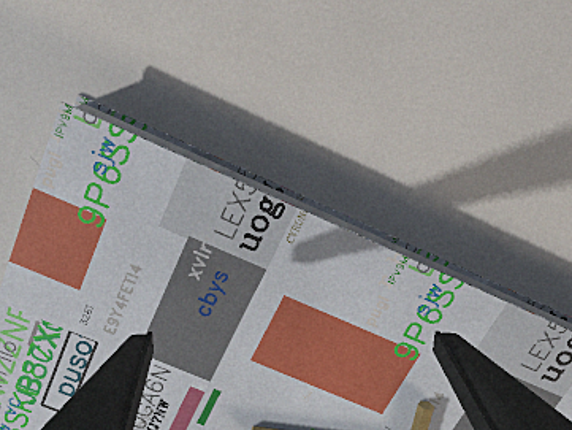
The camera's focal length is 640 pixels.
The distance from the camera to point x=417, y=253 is 7 inches.
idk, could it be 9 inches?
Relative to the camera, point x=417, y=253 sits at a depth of 7 inches.
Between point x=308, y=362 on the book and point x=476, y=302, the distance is 2 inches.
